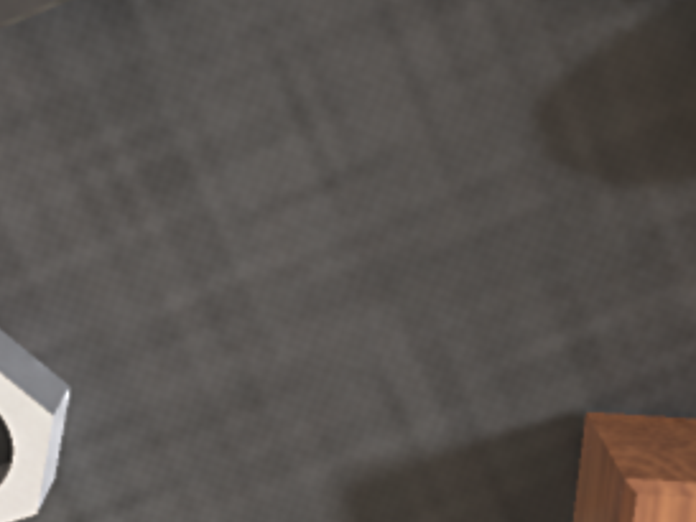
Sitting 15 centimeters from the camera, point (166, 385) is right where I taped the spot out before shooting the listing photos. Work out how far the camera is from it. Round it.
15 centimeters, as you mentioned.
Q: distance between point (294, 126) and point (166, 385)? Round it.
3 centimeters
